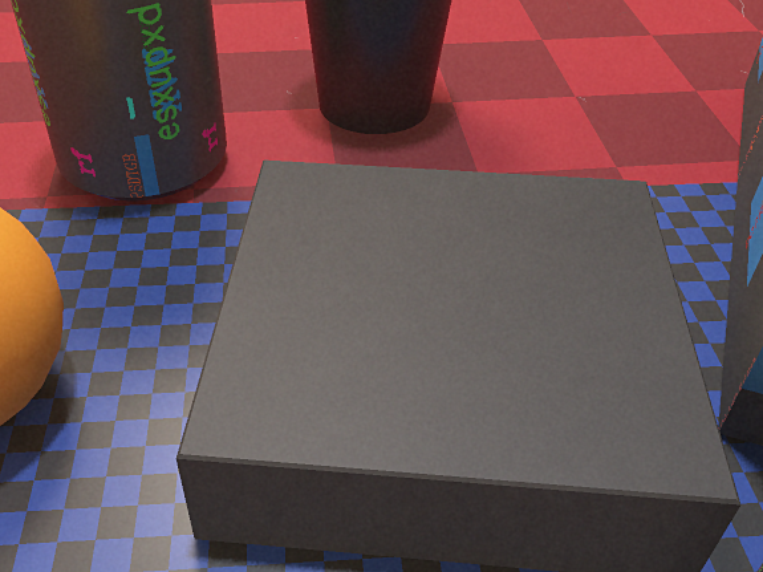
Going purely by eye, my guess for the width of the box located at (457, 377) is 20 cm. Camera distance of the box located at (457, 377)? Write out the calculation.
Actual size ≈ 12.4 cm
Opposite edges: (209, 341), (705, 385)
Size in the image = √((705 − 209)² + (385 − 341)²) = 498 px
Focal length ≈ 830 px
Distance from the camera = focal length × actual size / size in the image = 830 × 12.4 / 498 = 20.7 cm
